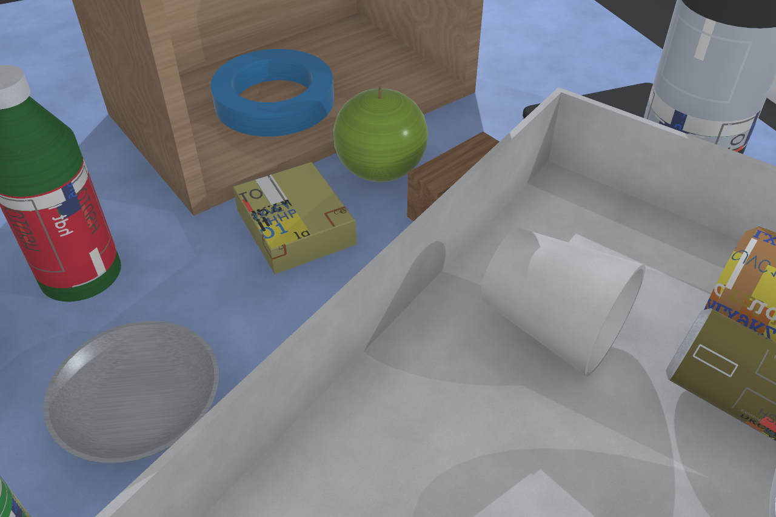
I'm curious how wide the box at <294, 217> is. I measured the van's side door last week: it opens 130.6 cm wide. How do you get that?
Distance from the camera ≈ 59.6 cm
Endpoints: (249, 231), (339, 199)
Span in the image = √((339 − 249)² + (231 − 199)²) = 96 px
Focal length ≈ 750 px
Real span = distance from the camera × span in the image / focal length = 59.6 × 96 / 750 = 7.6 cm
